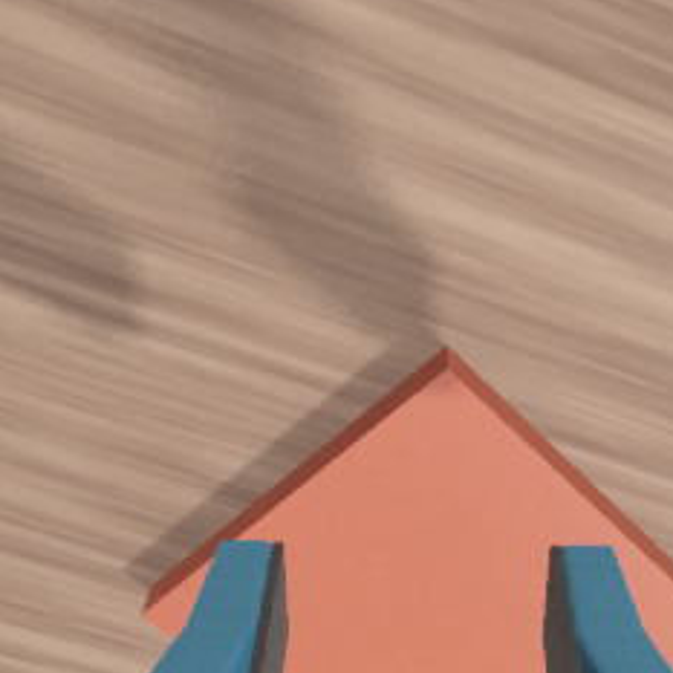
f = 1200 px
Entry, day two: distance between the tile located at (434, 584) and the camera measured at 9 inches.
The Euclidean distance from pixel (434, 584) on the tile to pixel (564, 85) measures 3.8 inches.
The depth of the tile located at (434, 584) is 9 inches.
